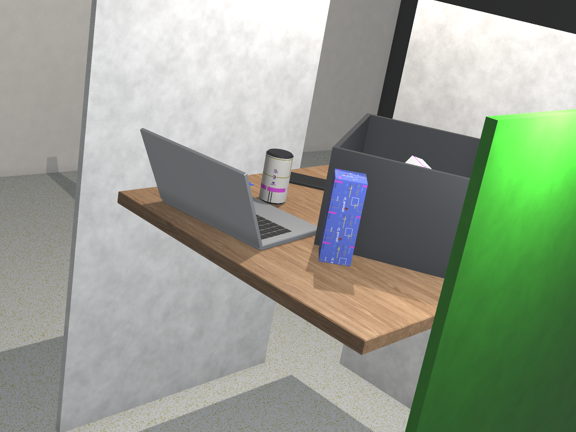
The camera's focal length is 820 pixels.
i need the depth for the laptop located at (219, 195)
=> The laptop located at (219, 195) is at a depth of 1.68 m.
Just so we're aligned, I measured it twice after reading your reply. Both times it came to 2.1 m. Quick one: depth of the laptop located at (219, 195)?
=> The laptop located at (219, 195) is at a depth of 2.1 m.
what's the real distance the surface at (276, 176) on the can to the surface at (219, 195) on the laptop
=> In the real scene, the surface at (276, 176) on the can and the surface at (219, 195) on the laptop are separated by 0.37 m, point to point.
